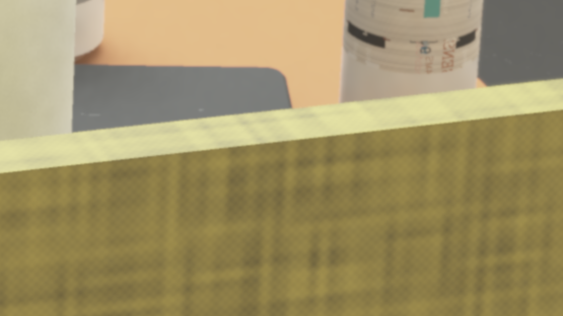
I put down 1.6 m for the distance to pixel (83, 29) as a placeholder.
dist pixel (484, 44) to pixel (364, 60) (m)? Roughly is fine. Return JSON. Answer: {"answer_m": 2.1}
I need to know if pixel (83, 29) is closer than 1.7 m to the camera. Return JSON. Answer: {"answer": false}
